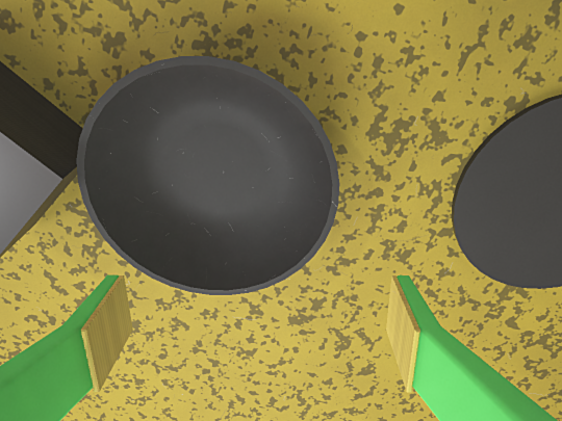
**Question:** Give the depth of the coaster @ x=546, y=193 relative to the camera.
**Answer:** 21 cm

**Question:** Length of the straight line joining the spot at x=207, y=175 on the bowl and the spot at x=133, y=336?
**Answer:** 12 cm

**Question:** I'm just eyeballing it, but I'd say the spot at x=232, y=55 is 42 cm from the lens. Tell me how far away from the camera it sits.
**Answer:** 19 cm

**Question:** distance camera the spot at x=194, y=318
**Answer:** 26 cm

